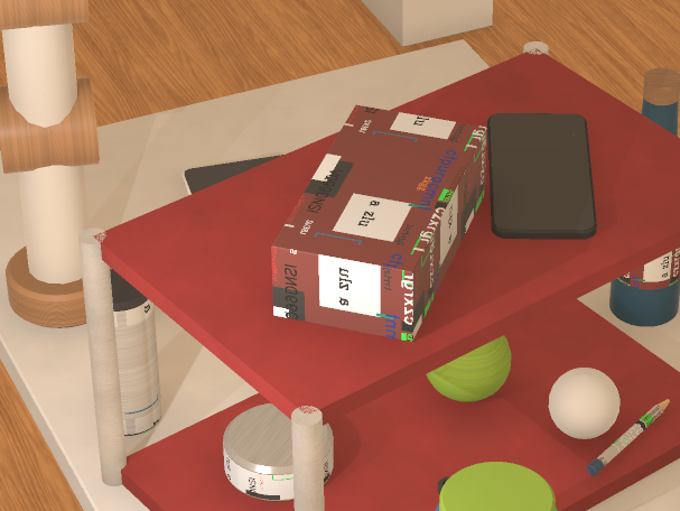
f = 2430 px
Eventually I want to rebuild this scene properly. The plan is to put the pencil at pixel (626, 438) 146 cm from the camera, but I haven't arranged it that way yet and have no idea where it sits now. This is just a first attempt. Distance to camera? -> 191 cm
